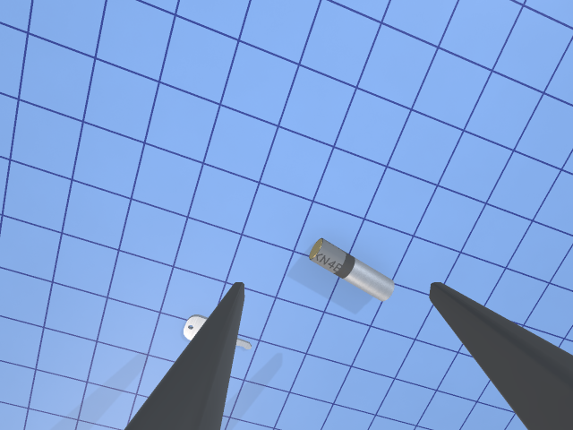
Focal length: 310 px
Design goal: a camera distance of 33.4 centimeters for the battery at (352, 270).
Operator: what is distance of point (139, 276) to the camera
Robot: Approx. 23.4 centimeters
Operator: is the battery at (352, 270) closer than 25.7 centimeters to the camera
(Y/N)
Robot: Y
